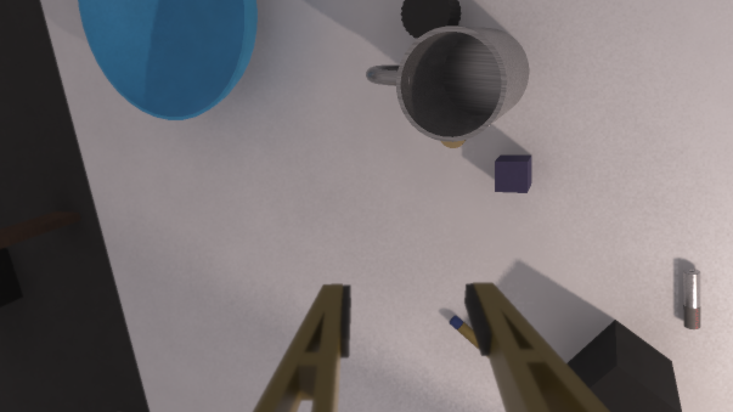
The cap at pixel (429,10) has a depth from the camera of 13.8 in.
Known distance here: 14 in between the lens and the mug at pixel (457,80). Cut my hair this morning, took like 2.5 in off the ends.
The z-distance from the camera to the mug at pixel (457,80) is 14 in.
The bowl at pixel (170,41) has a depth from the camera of 17.7 in.
